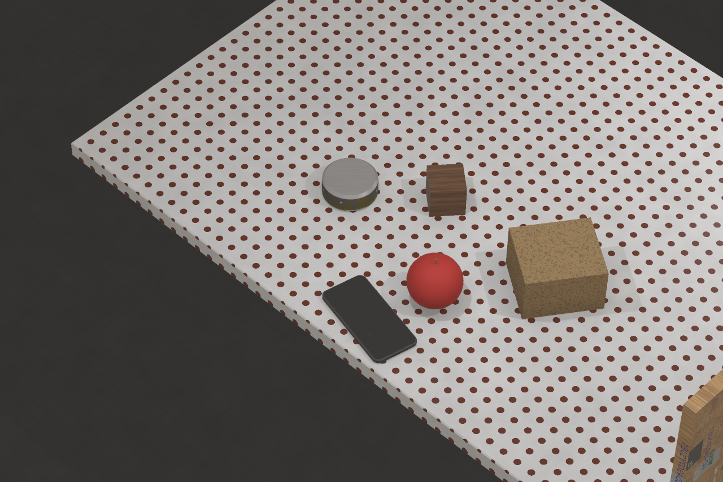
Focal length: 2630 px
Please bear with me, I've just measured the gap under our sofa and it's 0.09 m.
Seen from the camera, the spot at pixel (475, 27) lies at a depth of 4.22 m.
